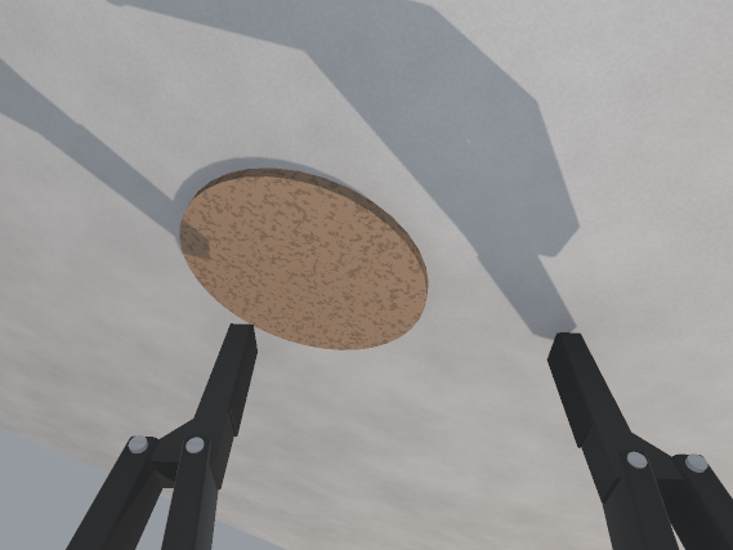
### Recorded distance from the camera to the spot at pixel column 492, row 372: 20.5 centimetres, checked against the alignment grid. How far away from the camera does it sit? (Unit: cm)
20.5

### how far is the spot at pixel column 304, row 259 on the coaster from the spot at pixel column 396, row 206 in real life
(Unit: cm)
3.9

